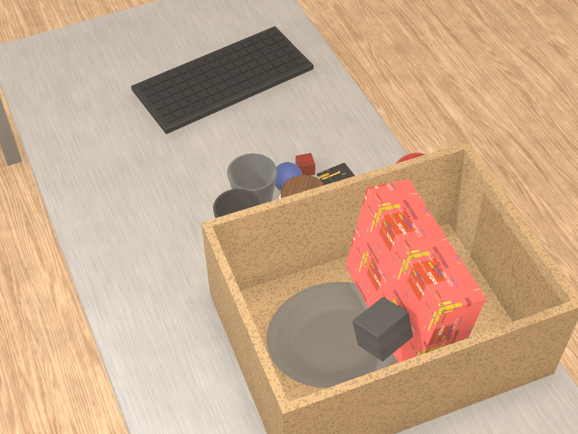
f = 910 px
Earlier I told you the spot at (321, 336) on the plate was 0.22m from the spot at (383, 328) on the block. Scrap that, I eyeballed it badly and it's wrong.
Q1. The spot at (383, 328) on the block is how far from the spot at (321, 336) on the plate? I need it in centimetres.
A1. 18.3

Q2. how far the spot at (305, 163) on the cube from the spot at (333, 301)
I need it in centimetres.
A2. 26.6

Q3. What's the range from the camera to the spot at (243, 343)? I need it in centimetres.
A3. 117.1

